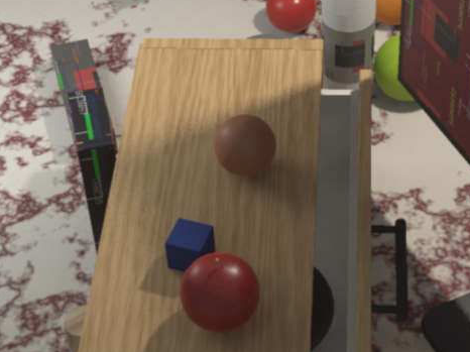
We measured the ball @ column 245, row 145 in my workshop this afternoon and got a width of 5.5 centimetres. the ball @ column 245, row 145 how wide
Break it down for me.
Physical size = 5.5 cm (your figure)
No estimate is needed, so the answer is 5.5 cm.
